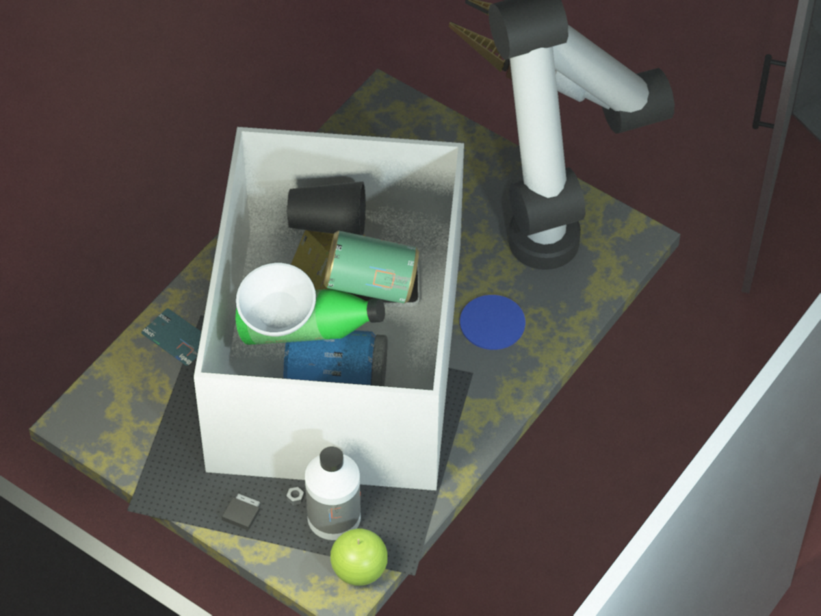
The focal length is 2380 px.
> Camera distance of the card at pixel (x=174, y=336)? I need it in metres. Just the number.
3.22
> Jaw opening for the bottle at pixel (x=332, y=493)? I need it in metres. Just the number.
0.07
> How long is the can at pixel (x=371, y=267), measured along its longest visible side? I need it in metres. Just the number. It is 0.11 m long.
0.11
